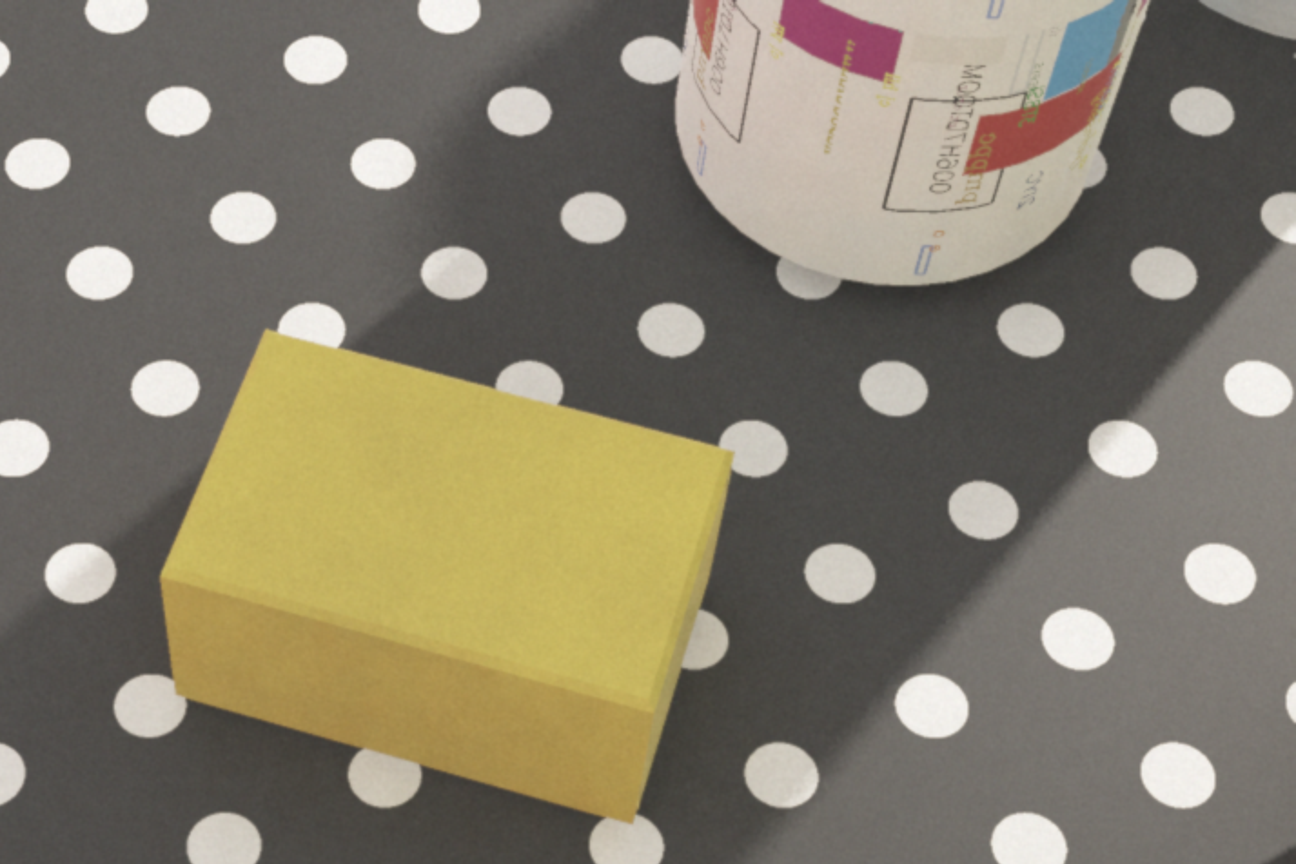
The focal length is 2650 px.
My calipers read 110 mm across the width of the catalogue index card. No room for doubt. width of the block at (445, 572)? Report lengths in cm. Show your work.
Depth: about 34.5 cm
Edges: (195, 499), (688, 639)
Span in pixels = sqrt((688 - 195)^2 + (639 - 499)^2) = 512 px
True span = depth * span in pixels / focal length = 34.5 * 512 / 2650 = 6.7 cm
